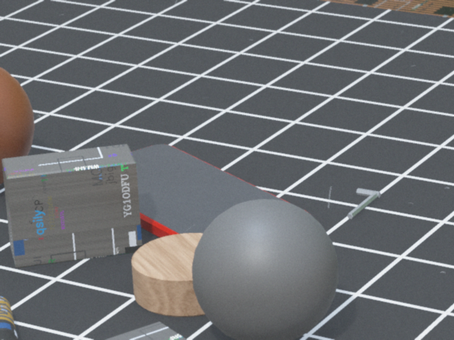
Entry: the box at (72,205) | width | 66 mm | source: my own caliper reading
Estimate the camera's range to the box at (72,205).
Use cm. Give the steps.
Actual span = 6.6 cm (as stated)
Edges: (7, 213), (138, 197)
Span in the image = √((138 − 7)² + (213 − 197)²) = 132 px
Focal length ≈ 2030 px
Depth = focal length × actual span ÷ span in the image = 2030 × 6.6 ÷ 132 = 101.5 cm
